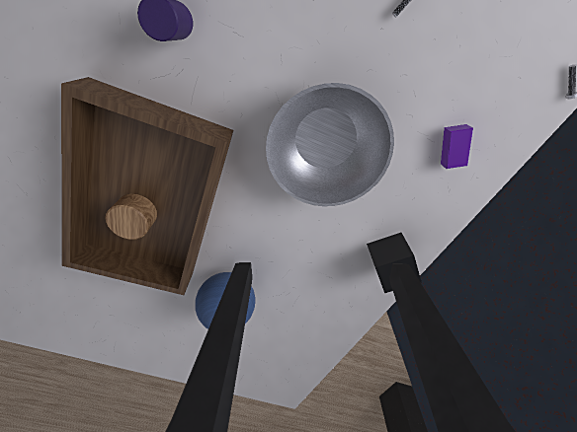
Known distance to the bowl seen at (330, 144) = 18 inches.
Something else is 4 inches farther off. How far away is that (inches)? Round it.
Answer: That would be 22 inches.
